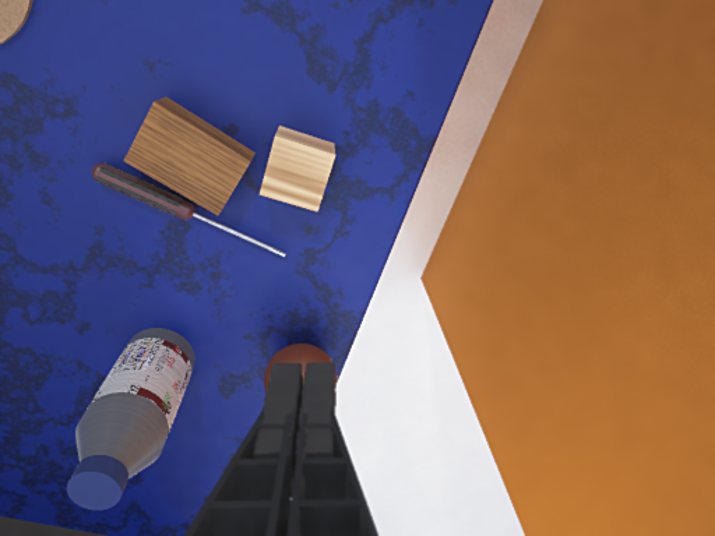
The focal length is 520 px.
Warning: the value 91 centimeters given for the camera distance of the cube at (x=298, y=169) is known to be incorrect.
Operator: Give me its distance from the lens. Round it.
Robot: The range from the camera to the cube at (x=298, y=169) is 33 centimeters.
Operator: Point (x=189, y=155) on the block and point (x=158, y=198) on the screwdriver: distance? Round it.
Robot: As the crow flies, point (x=189, y=155) on the block to point (x=158, y=198) on the screwdriver is 5 centimeters.
